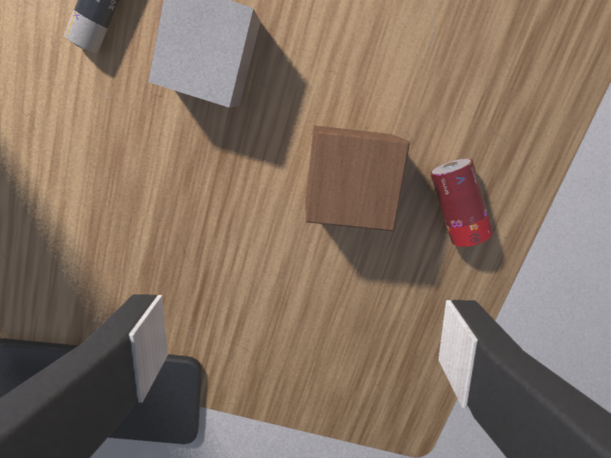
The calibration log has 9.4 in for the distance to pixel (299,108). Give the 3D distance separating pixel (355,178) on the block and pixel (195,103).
4 in.
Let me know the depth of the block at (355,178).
8.1 in.
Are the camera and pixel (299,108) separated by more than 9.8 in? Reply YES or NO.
NO.
